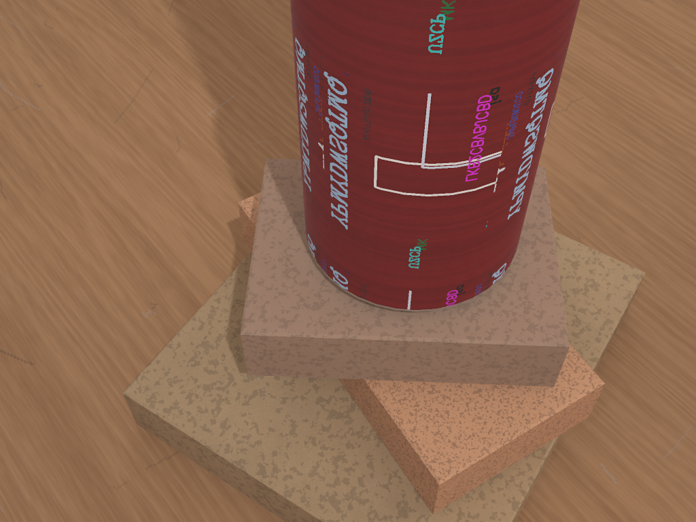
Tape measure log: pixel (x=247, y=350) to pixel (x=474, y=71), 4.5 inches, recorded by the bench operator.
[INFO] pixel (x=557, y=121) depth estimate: 15.7 inches
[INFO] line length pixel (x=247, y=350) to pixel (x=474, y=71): 4.5 inches
